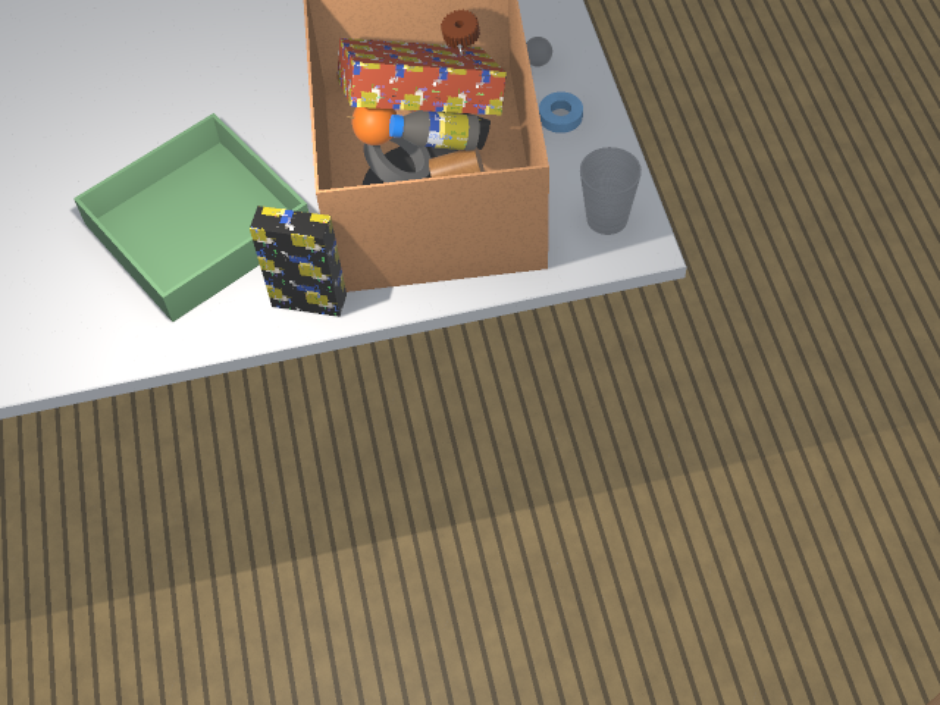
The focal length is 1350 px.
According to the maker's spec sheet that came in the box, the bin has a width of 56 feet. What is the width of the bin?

It looks closer to 0.8 feet, so I'd double-check that 56 feet.

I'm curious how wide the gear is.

About 0.2 feet.

